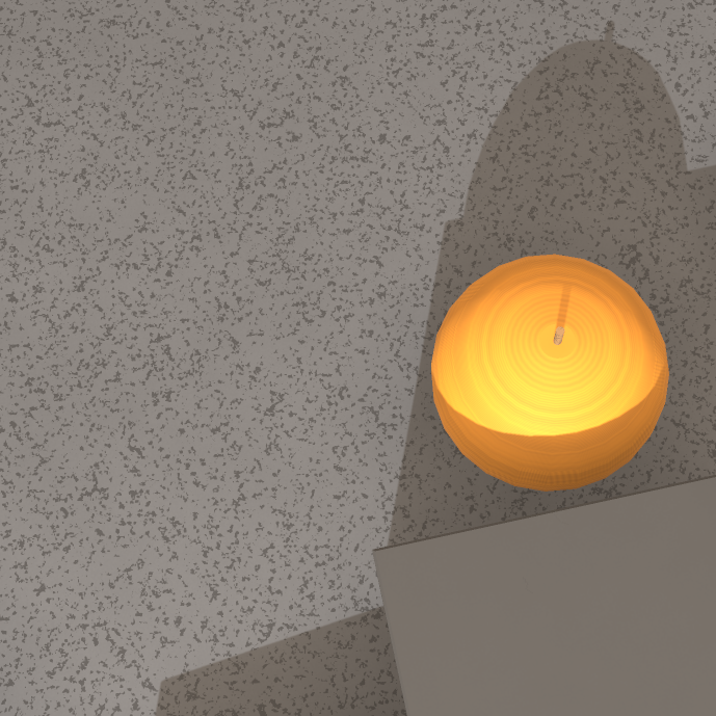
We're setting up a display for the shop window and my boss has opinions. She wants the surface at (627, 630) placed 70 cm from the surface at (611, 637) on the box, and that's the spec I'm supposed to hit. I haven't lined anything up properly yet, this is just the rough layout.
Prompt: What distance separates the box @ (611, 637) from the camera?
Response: 43.4 cm

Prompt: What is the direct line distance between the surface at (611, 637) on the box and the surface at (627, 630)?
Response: 0.5 cm

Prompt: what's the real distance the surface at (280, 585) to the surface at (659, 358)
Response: 14.5 cm

